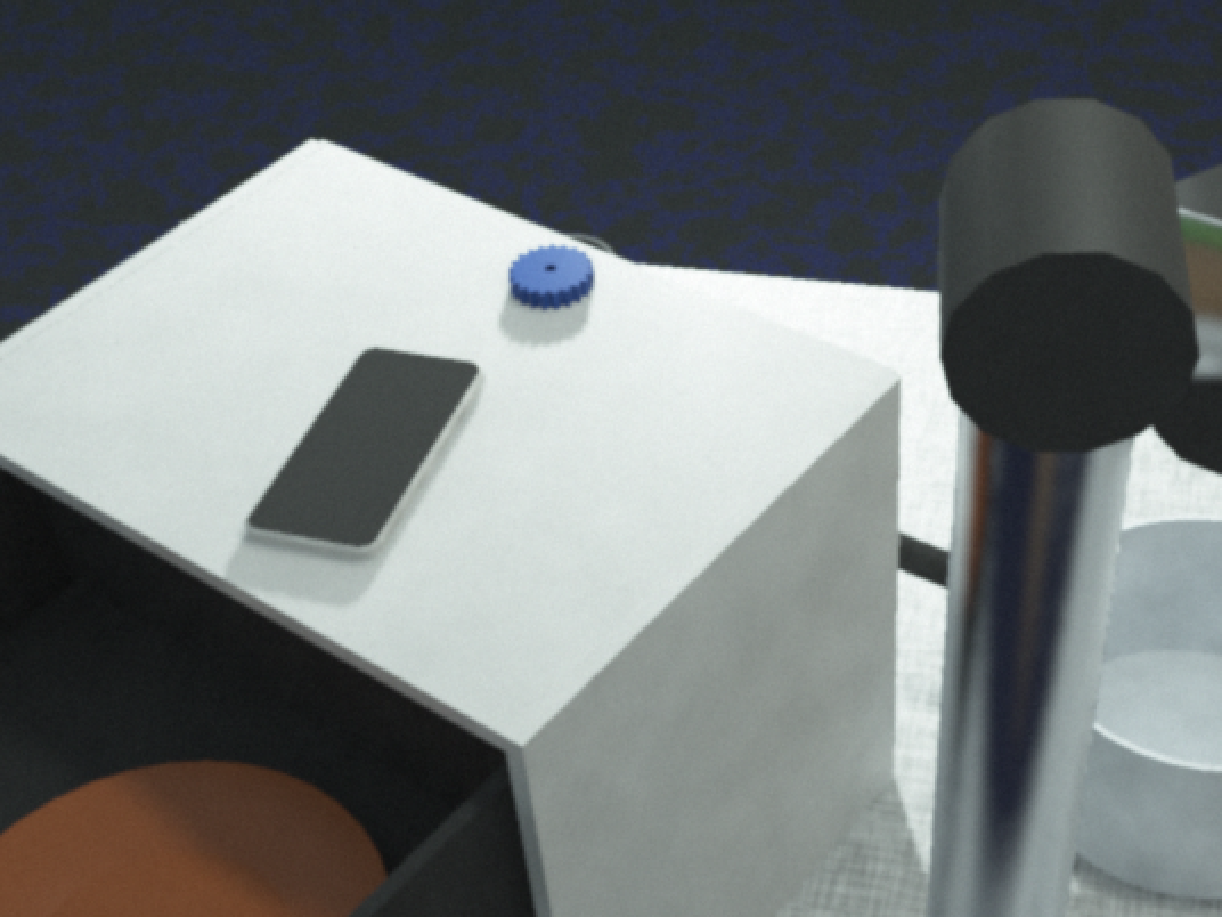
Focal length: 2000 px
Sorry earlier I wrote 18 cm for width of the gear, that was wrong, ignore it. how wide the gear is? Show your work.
Depth ≈ 106.1 cm
Endpoints: (509, 277), (593, 277)
Apparent size = 593 - 509 = 84 px
Actual size = depth * apparent size / focal length = 106.1 * 84 / 2000 = 4.5 cm
